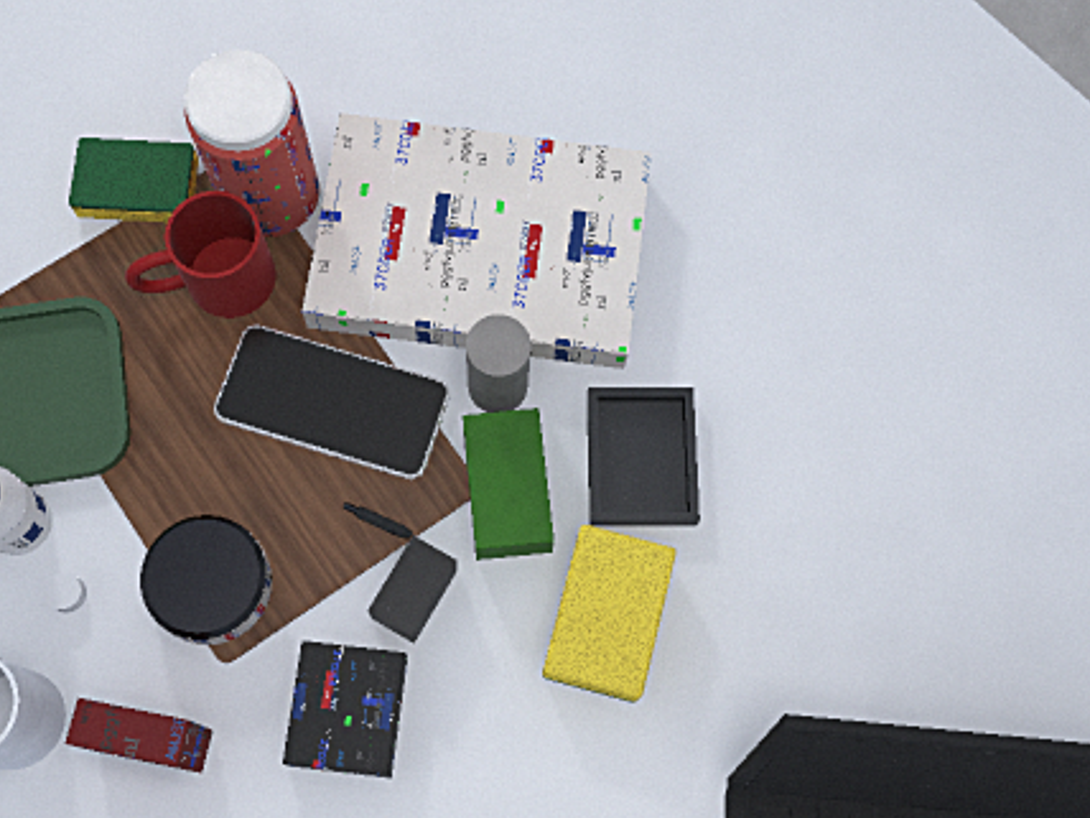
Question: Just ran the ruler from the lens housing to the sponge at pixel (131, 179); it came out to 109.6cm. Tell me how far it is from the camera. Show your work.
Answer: Distance ≈ 109.6 cm (your figure)
Answer: 109.6 cm
